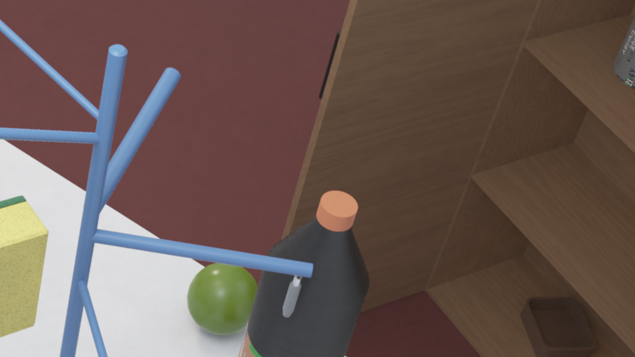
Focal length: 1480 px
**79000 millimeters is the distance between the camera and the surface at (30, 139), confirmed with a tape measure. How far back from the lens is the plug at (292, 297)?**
Roughly 1154 millimeters

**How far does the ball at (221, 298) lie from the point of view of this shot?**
Roughly 1407 millimeters

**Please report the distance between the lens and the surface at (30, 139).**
About 1001 millimeters, going by the photo. Is 79000 millimeters a typo?

